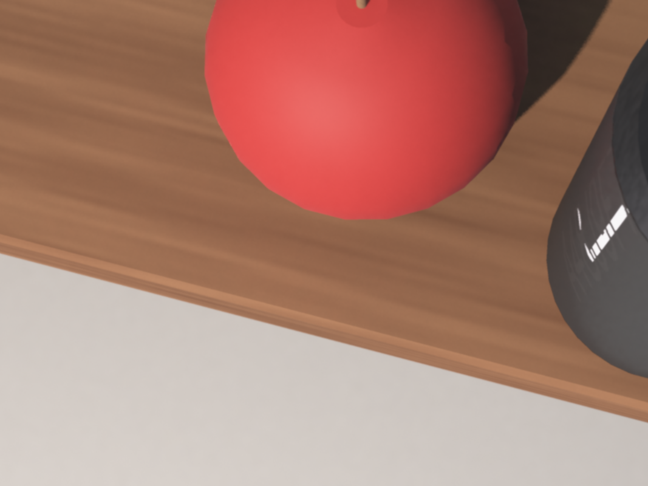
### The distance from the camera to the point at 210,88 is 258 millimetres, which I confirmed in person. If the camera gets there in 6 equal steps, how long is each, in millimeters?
43

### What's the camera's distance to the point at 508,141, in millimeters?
289

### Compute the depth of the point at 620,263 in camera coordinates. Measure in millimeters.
211

